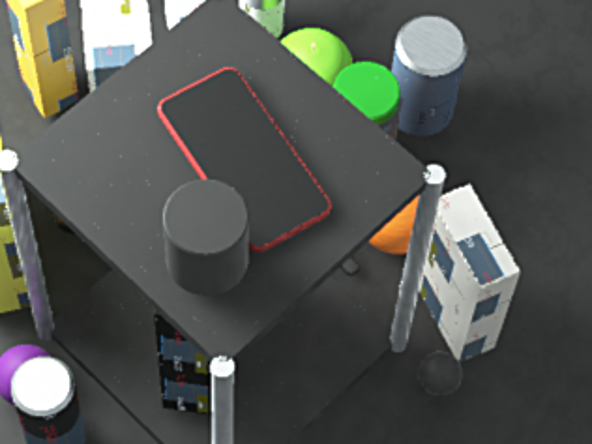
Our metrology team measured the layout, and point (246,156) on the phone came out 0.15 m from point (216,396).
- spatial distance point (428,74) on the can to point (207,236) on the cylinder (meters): 0.38
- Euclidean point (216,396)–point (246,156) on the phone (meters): 0.15
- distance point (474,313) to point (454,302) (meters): 0.03
